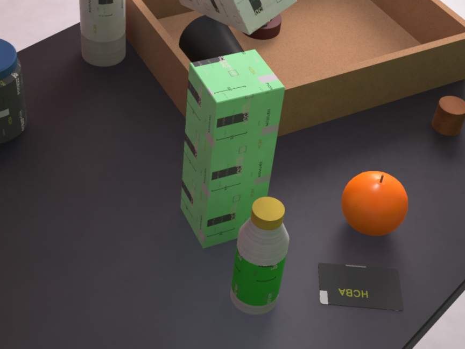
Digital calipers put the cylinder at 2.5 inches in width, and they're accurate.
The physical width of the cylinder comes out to 2.5 inches.
